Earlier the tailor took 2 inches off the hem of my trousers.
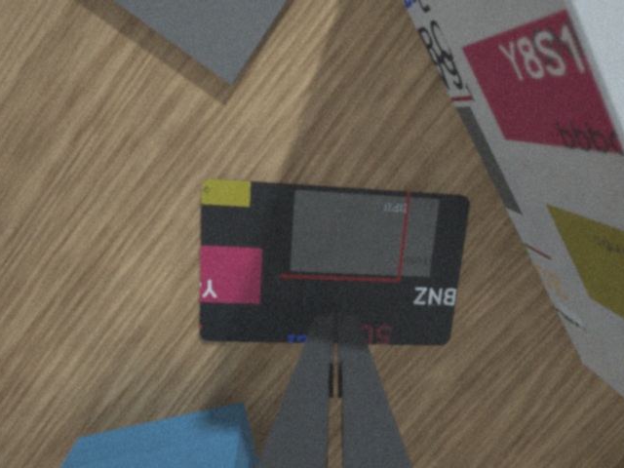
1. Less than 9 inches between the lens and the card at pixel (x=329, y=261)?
Yes.
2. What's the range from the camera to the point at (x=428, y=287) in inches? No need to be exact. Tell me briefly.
Depth: 6 inches.
